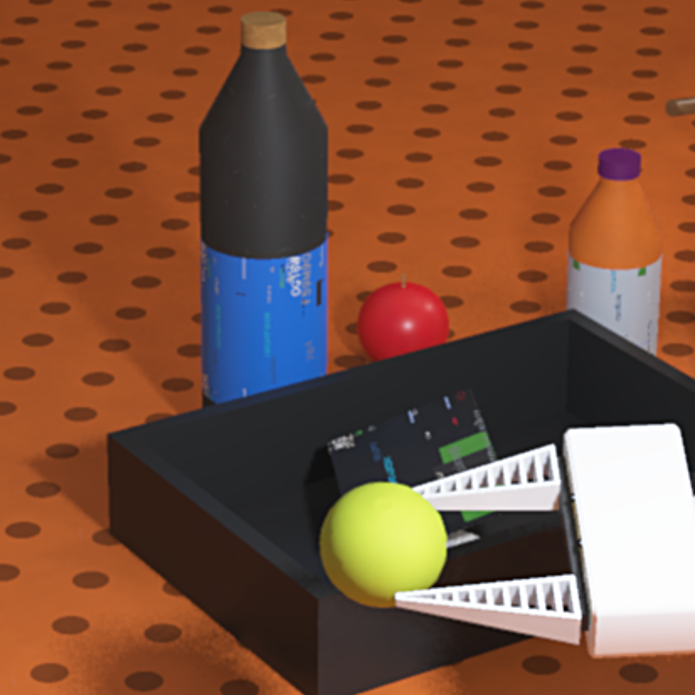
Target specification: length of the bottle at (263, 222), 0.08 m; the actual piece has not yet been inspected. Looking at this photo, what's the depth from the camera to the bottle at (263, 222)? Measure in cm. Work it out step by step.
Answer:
True span: about 26.2 cm
Edges: (263, 12), (263, 391)
Span in the image = 391 - 12 = 379 px
Focal length: about 3180 px
Distance = focal length * true span / span in the image = 3180 * 26.2 / 379 = 219.8 cm
